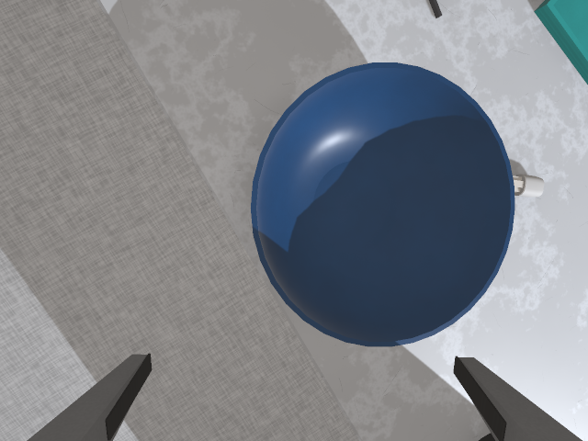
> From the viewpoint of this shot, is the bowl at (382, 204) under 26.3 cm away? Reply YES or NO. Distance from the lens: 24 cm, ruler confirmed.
YES
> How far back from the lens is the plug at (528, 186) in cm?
25.2 cm
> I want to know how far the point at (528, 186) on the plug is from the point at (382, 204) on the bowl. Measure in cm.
10.2 cm
